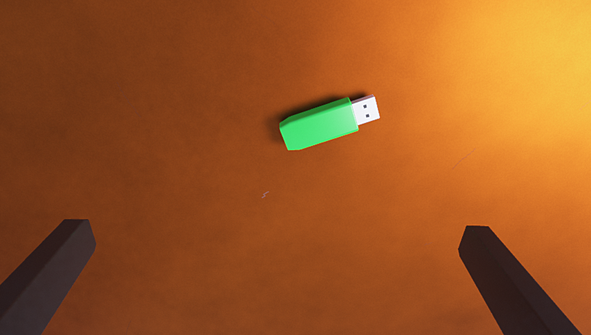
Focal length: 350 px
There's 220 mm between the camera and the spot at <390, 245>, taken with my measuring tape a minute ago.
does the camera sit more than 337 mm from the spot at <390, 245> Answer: No
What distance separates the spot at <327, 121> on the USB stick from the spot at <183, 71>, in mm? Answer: 73
